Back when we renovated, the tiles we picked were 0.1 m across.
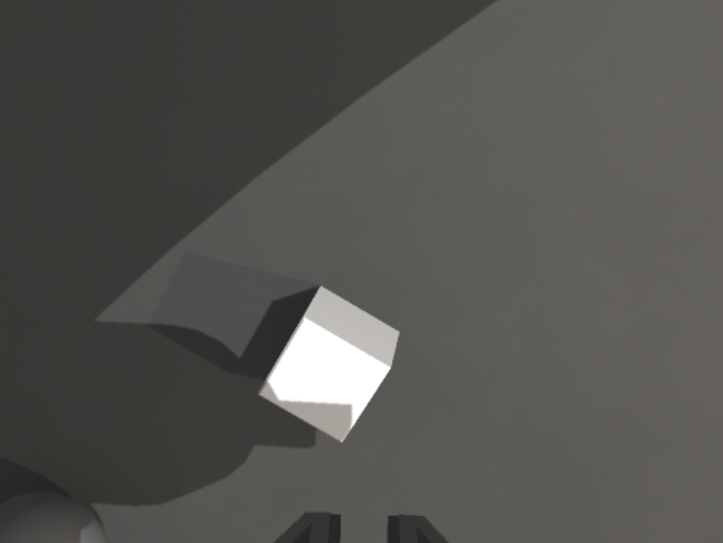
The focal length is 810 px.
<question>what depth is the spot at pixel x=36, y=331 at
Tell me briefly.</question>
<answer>Approximately 0.25 m.</answer>
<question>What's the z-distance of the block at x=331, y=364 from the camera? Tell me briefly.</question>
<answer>It's 0.211 m away.</answer>
